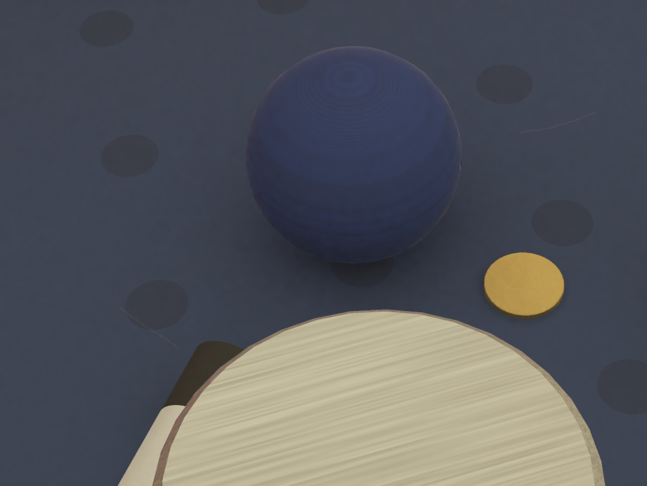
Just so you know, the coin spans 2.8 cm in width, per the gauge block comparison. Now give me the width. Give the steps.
True span = 2.8 cm (as stated)
So the width is 2.8 cm.
